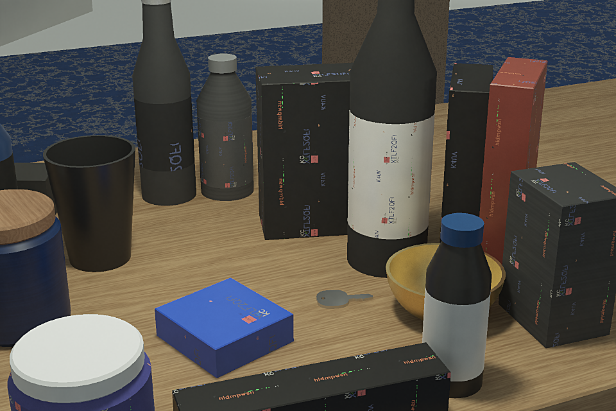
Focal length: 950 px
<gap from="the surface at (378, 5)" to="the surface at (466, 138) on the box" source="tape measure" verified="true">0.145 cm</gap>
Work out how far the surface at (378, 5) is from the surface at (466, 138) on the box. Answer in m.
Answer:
That 0.145 cm doesn't fit this picture. I'd estimate 0.145 m.
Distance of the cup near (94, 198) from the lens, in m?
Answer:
~0.849 m.
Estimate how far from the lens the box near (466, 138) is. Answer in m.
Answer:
~0.855 m.
